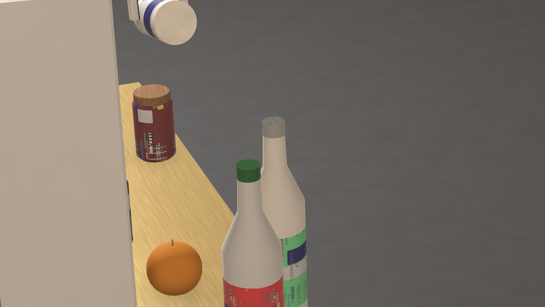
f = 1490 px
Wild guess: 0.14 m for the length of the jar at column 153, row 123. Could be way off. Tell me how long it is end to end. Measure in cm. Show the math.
Depth ≈ 249.5 cm
Opposite edges: (151, 84), (156, 162)
Size in the image = √((156 - 151)² + (162 - 84)²) = 78 px
Real size = depth · size in the image / focal length = 249.5 · 78 / 1490 = 13.1 cm
